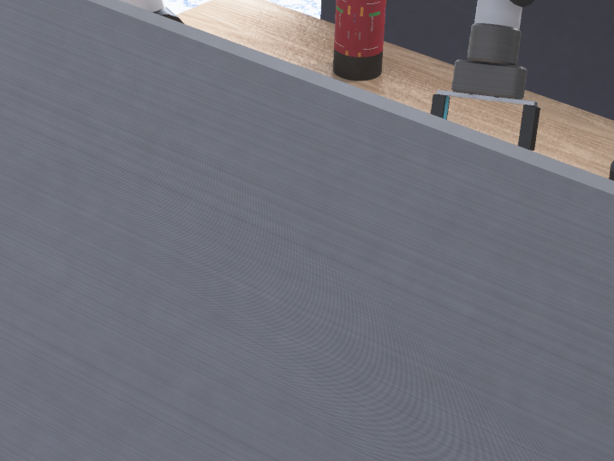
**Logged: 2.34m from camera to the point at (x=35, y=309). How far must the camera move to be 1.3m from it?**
1.04m

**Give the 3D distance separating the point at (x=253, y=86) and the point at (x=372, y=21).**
1.52m

